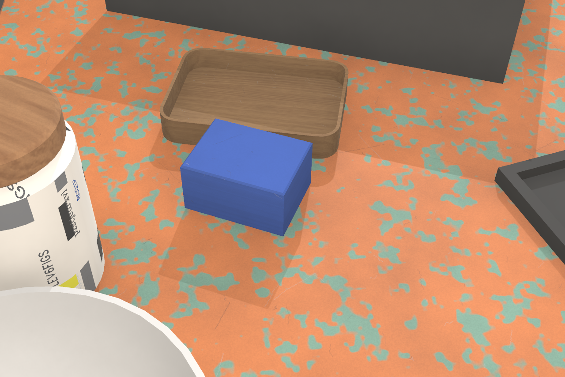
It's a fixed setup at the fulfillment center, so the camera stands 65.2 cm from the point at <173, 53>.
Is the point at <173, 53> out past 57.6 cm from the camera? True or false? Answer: True.
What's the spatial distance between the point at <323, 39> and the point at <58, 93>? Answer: 23.2 cm.
